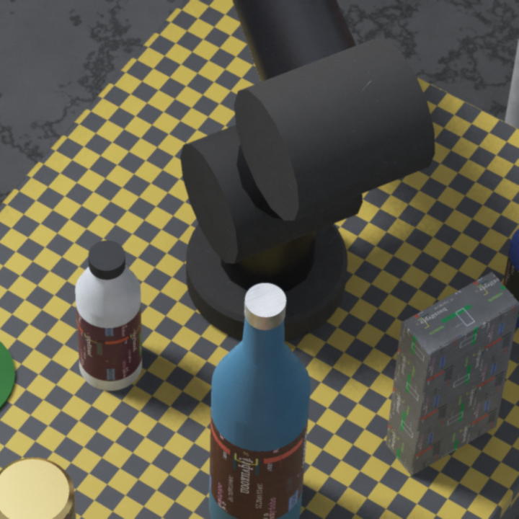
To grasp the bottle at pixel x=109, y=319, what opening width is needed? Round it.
The width of the bottle at pixel x=109, y=319 is 5cm.
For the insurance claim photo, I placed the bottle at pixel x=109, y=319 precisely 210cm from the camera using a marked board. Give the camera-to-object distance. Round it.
Seen from the camera, the bottle at pixel x=109, y=319 lies at a depth of 210cm.
